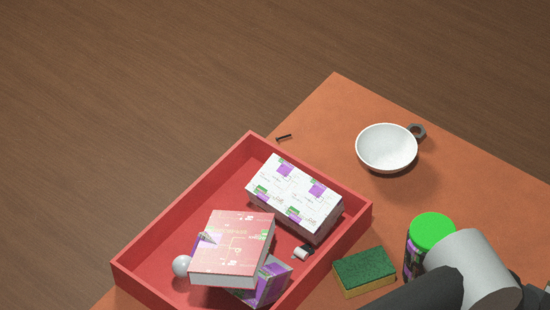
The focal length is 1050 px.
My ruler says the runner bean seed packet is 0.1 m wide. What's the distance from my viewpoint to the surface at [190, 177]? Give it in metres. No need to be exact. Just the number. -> 2.9
